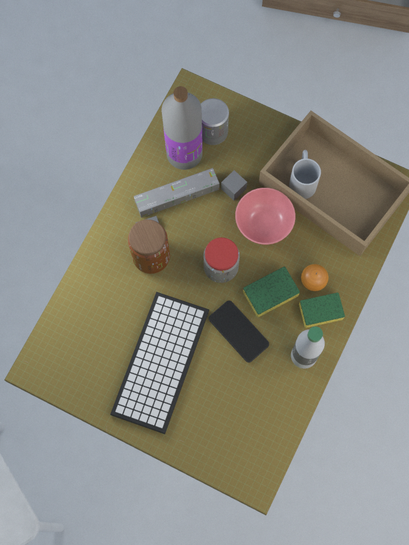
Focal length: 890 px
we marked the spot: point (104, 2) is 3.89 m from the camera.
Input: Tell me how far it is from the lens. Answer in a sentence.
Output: It's 3.89 m away.
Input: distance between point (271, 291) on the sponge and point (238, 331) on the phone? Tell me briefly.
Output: 0.13 m
